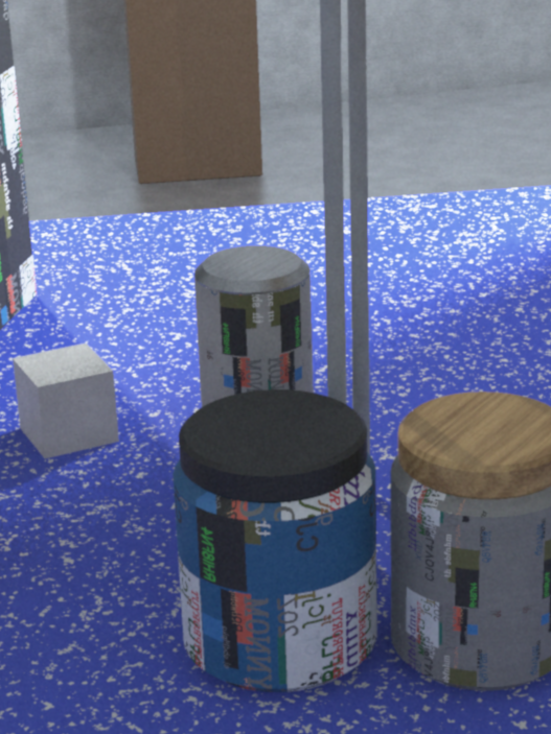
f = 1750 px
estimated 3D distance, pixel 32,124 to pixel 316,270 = 2936 mm
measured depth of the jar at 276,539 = 682 mm
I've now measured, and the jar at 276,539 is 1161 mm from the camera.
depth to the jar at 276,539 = 1161 mm
